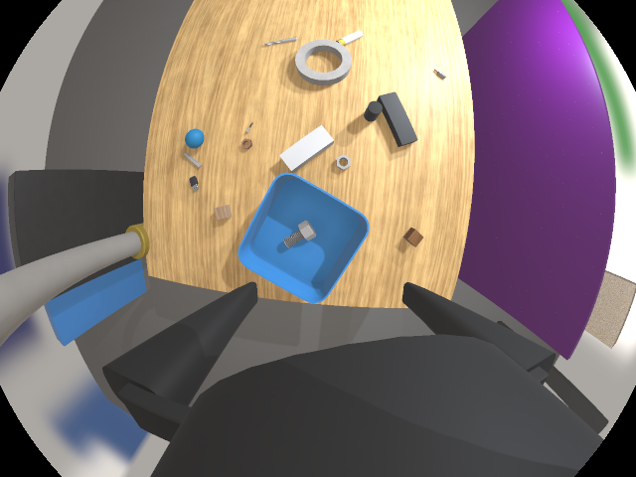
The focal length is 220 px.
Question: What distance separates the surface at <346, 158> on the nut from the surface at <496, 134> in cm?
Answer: 57

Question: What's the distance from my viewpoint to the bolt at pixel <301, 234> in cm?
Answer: 40

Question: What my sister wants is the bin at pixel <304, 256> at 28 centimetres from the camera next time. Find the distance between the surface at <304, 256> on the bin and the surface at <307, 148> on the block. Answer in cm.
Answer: 21

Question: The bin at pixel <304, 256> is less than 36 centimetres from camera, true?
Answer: No.

